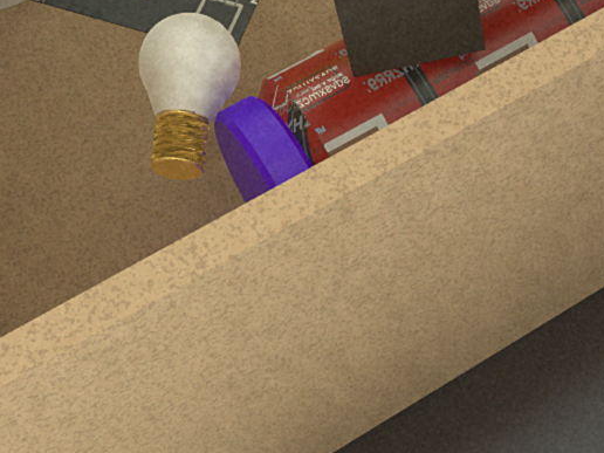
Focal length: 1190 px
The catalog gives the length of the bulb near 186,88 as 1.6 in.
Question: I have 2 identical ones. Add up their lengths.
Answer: 3.2 in

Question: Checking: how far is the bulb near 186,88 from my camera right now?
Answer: 11.6 in

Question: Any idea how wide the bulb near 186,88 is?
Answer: 0.8 in

